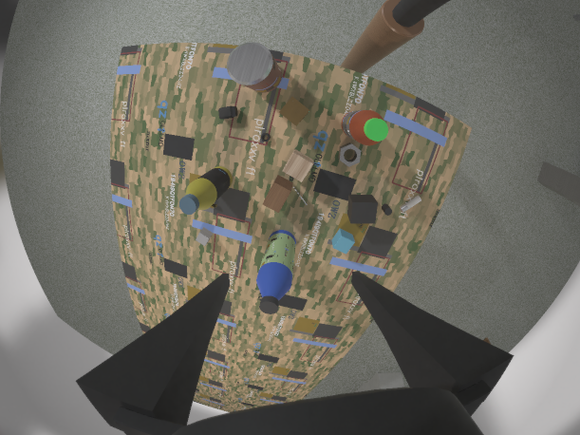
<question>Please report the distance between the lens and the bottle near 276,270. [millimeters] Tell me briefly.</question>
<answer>Close to 377 millimeters.</answer>
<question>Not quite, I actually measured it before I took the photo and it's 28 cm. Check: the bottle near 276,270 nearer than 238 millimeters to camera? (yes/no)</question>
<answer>no</answer>
